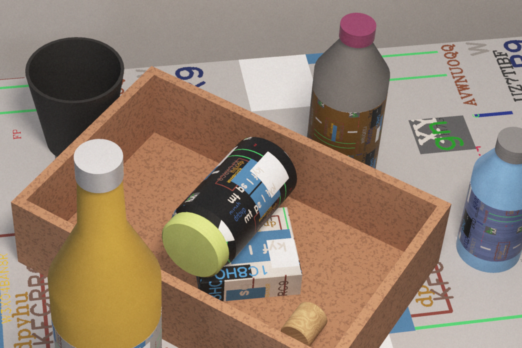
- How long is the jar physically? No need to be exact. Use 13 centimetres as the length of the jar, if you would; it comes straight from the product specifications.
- 13 centimetres.
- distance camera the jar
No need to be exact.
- Approx. 108 centimetres.
